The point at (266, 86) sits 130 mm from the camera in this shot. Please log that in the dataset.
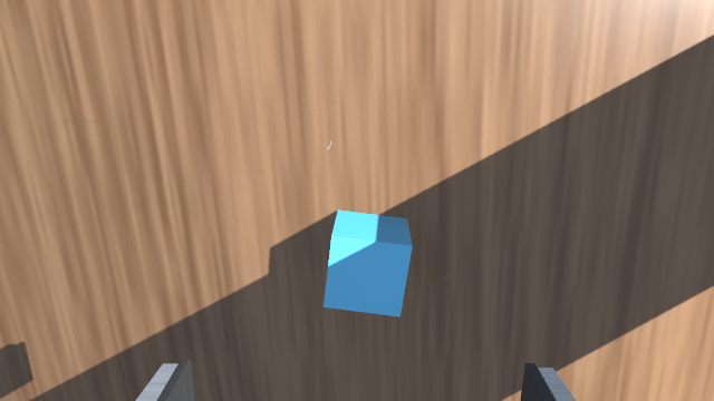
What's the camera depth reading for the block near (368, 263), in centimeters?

12.2

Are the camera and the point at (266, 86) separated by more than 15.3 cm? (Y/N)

N.

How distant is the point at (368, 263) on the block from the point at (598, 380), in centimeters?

9.3

